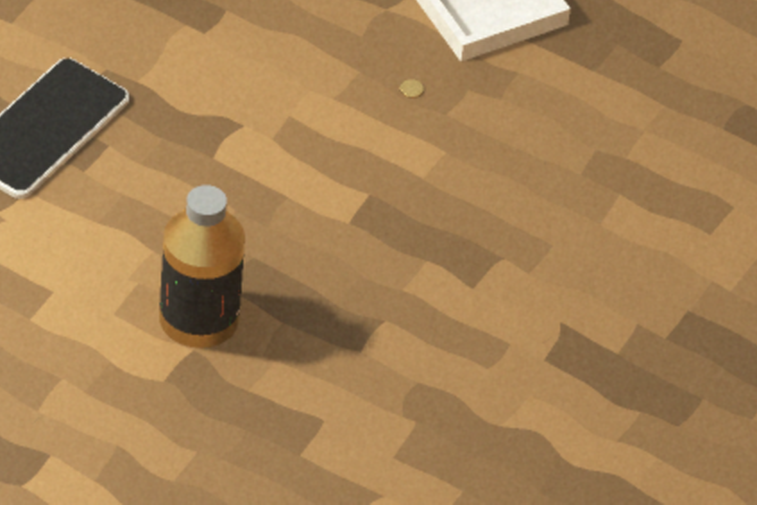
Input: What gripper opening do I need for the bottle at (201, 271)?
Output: 0.06m
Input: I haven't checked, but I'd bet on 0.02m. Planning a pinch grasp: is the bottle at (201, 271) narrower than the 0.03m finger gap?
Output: No
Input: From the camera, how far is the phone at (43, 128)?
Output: 4.11m
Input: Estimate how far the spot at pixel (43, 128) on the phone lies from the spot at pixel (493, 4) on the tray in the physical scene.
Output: 0.4m
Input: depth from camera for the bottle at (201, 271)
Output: 3.9m
